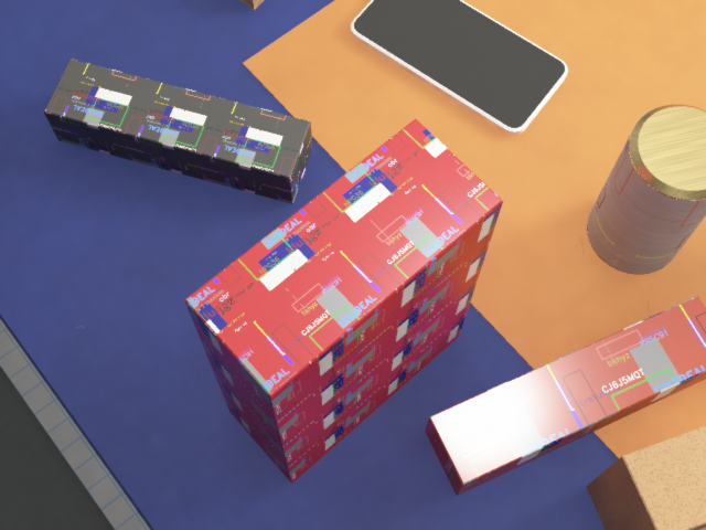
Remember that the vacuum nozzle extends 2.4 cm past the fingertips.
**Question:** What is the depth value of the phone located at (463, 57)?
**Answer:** About 75.4 cm.

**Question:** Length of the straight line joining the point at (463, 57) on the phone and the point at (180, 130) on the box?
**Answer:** About 22.4 cm.

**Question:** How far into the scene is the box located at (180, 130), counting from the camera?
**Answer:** About 69 cm.

